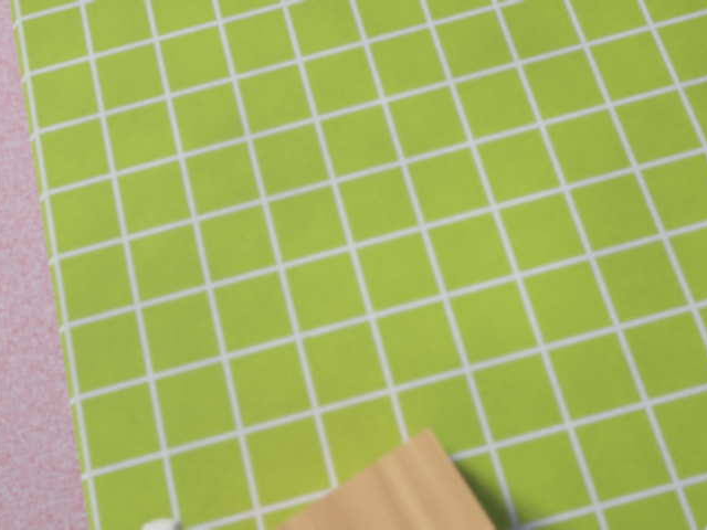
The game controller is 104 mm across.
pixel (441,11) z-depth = 149 mm
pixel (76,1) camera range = 156 mm
